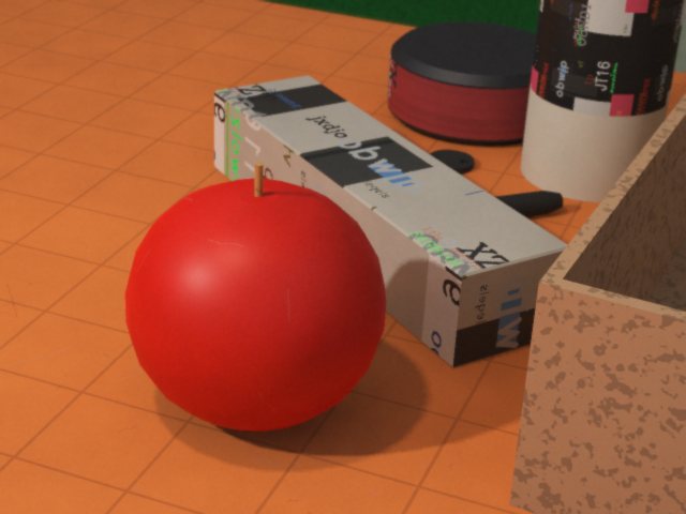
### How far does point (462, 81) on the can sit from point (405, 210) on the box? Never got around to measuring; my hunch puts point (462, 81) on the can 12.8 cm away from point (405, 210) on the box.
14.8 cm

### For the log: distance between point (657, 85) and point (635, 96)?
1.2 cm

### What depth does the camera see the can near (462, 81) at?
60.9 cm

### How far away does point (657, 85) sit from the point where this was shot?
56 cm

